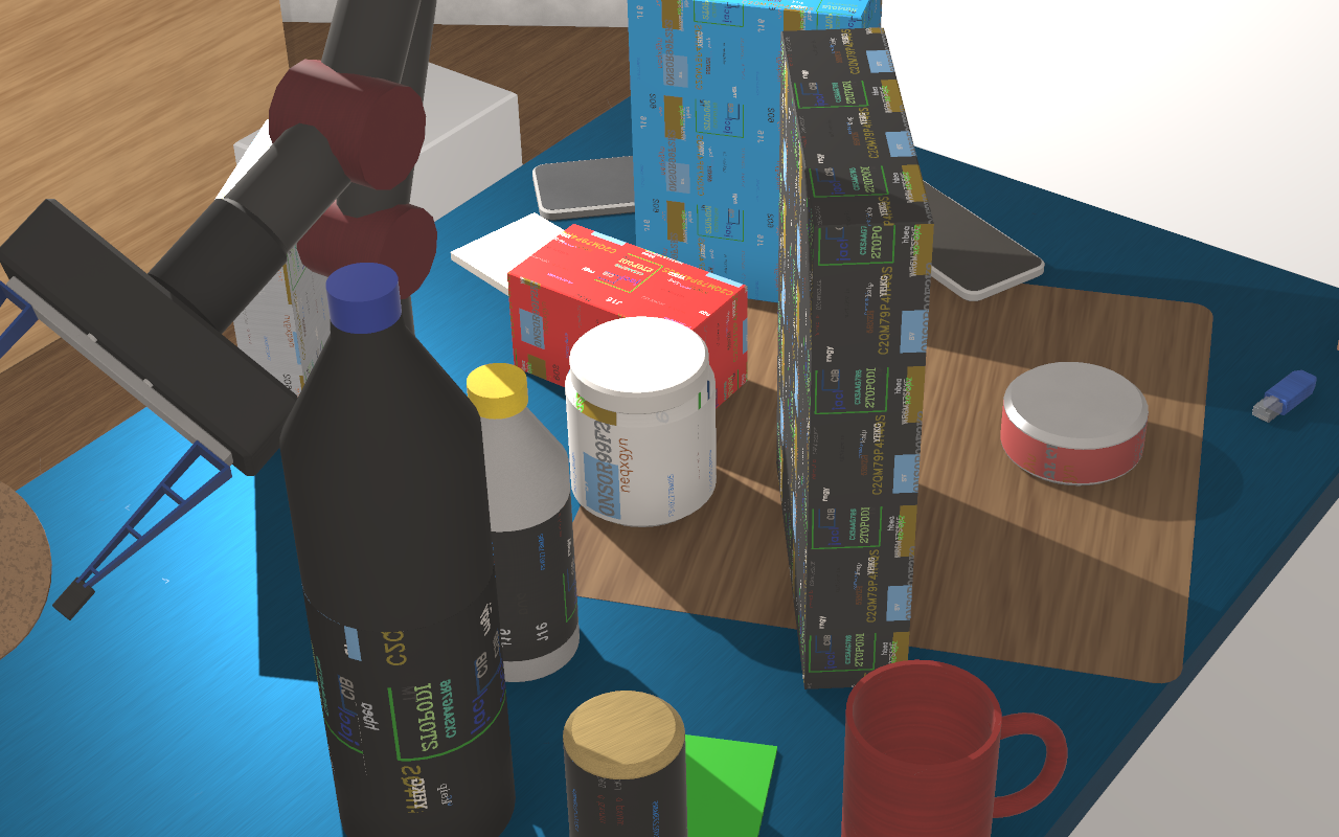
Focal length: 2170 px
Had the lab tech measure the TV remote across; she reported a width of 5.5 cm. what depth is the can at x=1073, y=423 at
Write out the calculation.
Real size ≈ 8.4 cm
Edges: (1001, 423), (1147, 423)
Size in the image = 1147 - 1001 = 146 px
Distance = focal length · real size / size in the image = 2170 · 8.4 / 146 = 124.8 cm
